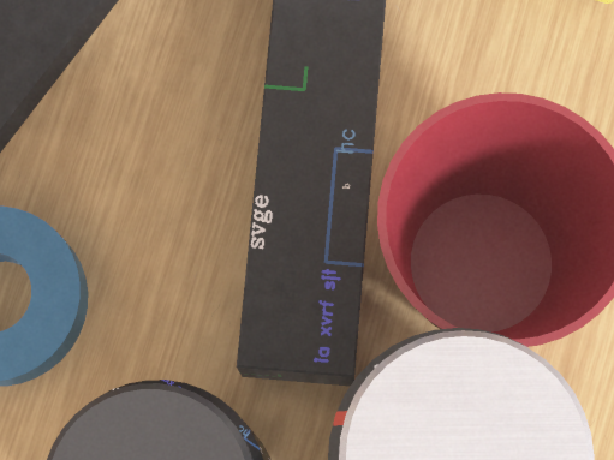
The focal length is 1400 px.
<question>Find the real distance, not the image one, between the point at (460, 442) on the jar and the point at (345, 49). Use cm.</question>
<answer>About 19.8 cm.</answer>
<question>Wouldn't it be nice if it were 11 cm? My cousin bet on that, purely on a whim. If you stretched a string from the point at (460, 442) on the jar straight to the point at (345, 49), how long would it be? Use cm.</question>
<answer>About 19.8 cm.</answer>
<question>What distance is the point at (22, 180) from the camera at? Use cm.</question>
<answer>About 57.9 cm.</answer>
